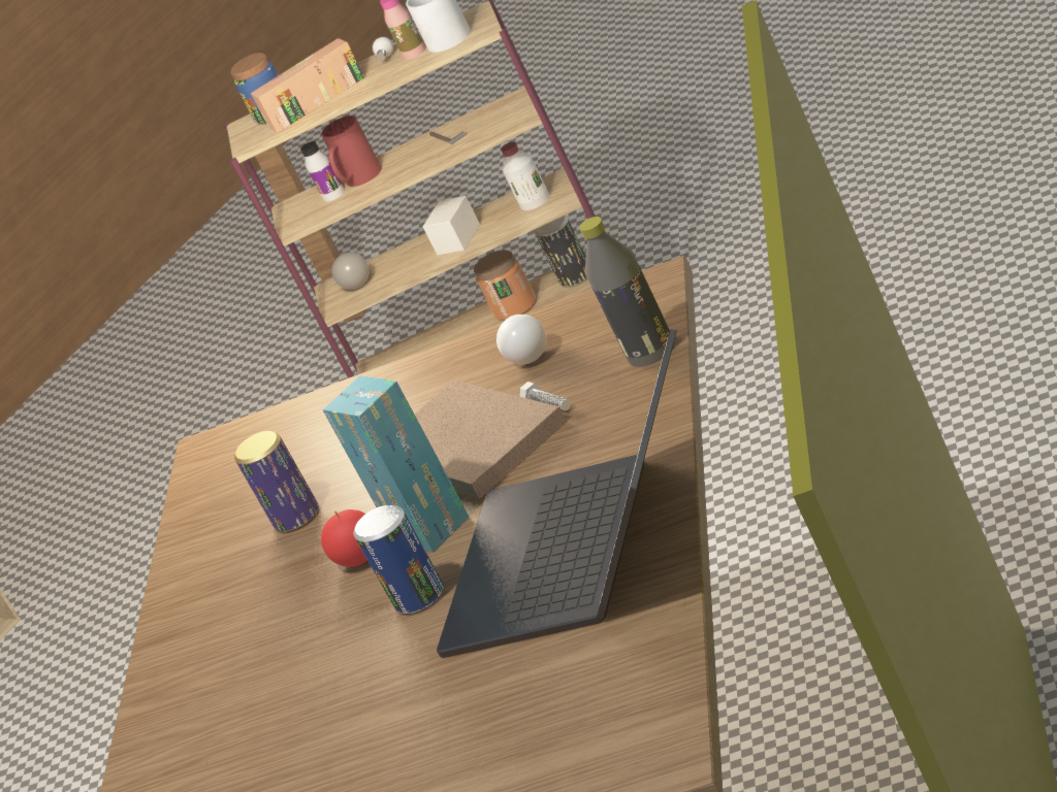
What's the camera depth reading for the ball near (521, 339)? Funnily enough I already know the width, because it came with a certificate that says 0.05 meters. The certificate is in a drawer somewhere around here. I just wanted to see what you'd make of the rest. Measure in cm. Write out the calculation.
Real size ≈ 5.0 cm, as given
Endpoints: (497, 339), (546, 339)
Size in the image = 546 − 497 = 49 px
Focal length ≈ 2950 px
Depth = focal length × real size ÷ size in the image = 2950 × 5.0 ÷ 49 = 301.0 cm
